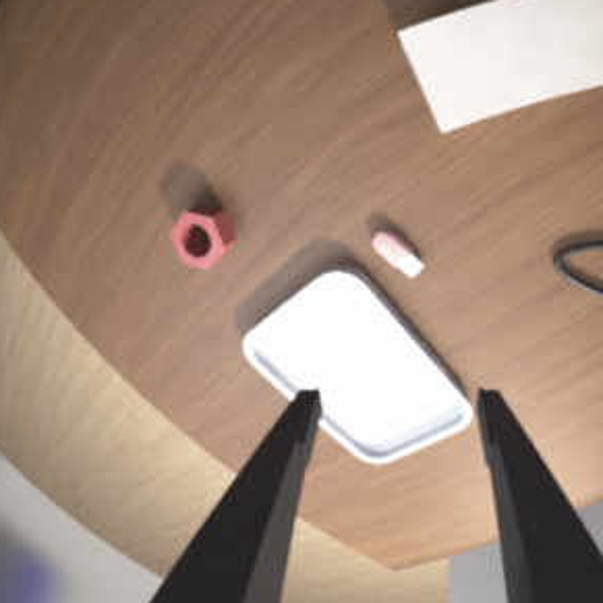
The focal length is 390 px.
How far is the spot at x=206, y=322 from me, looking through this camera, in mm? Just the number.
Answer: 323
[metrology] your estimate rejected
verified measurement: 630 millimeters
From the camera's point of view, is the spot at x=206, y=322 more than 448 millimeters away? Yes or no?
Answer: yes
